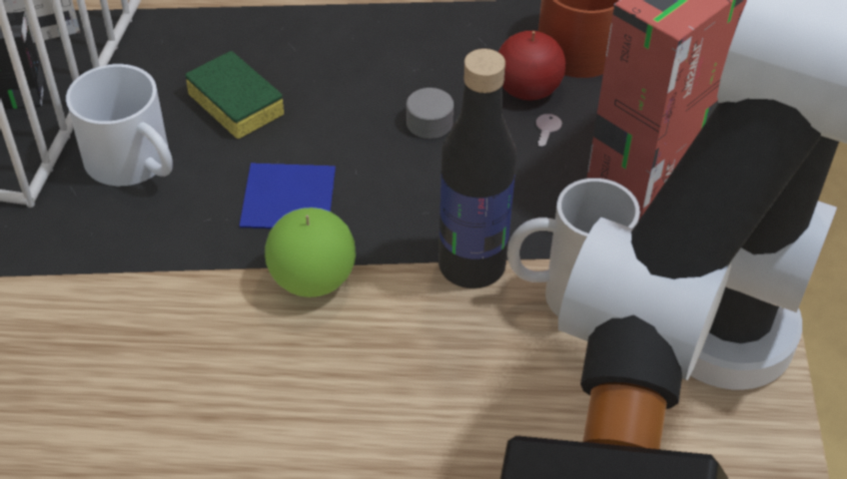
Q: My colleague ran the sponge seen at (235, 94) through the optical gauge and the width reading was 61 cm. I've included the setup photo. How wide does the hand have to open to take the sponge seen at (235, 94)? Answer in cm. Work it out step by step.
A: 61 cm can't be right, so I'll go by the picture.
Depth ≈ 121.4 cm
Endpoints: (214, 116), (255, 72)
Size in the image = √((255 - 214)² + (116 - 72)²) = 60 px
Focal length ≈ 1250 px
Physical size = depth · size in the image / focal length = 121.4 · 60 / 1250 = 5.8 cm
